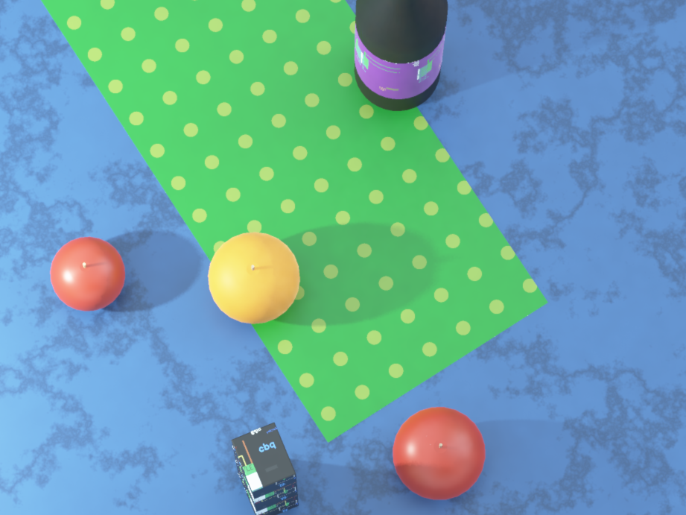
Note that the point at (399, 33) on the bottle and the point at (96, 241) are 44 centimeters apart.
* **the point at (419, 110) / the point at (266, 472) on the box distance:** 55 centimeters.
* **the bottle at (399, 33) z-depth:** 334 centimeters.
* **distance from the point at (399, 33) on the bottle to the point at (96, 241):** 44 centimeters.
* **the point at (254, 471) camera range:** 326 centimeters.
